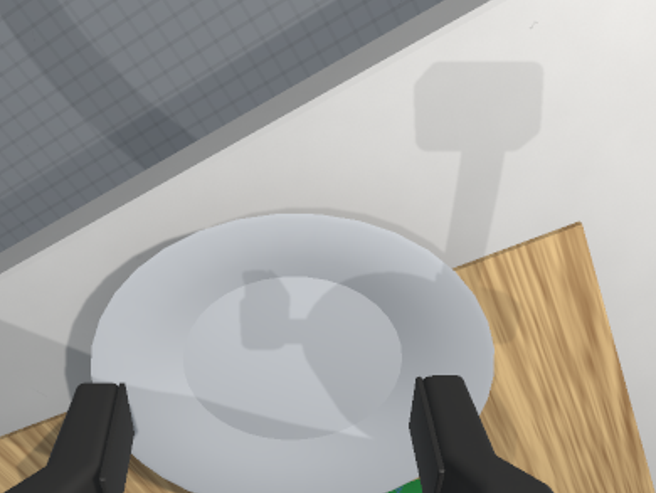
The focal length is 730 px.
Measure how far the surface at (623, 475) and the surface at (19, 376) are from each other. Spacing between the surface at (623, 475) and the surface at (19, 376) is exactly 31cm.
31cm
